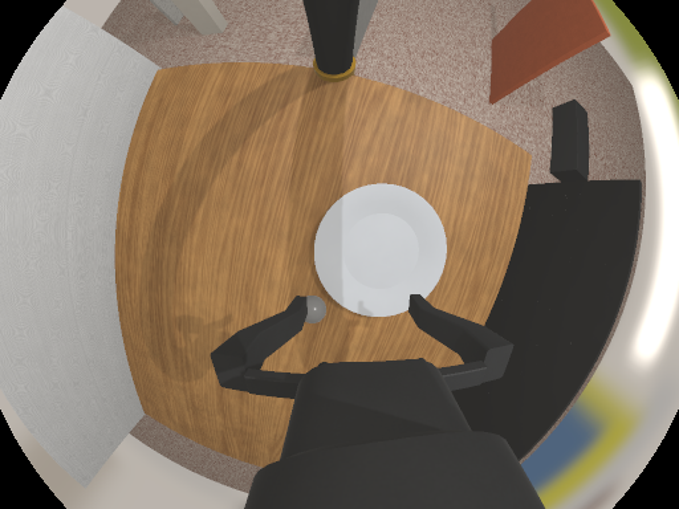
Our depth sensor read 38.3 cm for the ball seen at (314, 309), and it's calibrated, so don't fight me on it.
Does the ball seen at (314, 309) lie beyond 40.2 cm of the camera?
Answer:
No
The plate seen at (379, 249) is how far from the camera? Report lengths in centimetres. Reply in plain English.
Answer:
40.8 cm.
